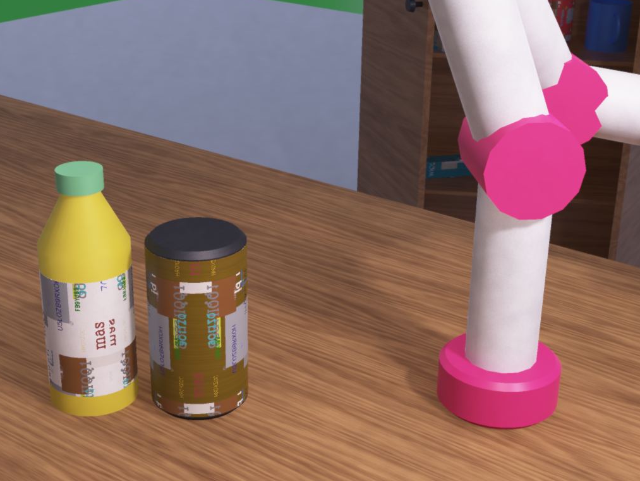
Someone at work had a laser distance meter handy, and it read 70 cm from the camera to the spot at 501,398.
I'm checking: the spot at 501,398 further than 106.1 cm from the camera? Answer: No.
